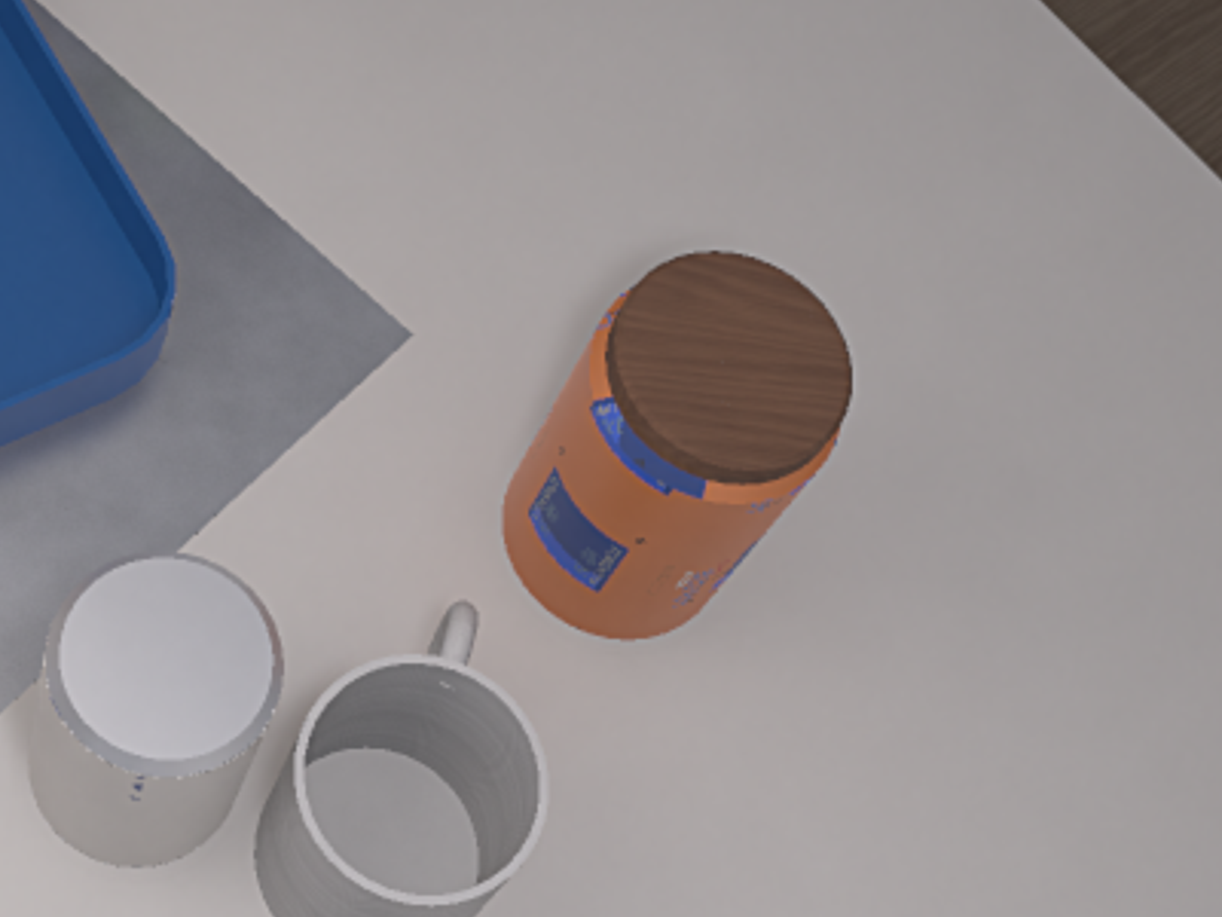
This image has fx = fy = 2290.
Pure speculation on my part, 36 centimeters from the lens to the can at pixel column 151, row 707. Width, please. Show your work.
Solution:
Distance ≈ 69.6 cm
Edge pixels: (45, 674), (257, 745)
Apparent span = sqrt((257 - 45)^2 + (745 - 674)^2) = 224 px
True span = distance * apparent span / focal length = 69.6 * 224 / 2290 = 6.8 cm
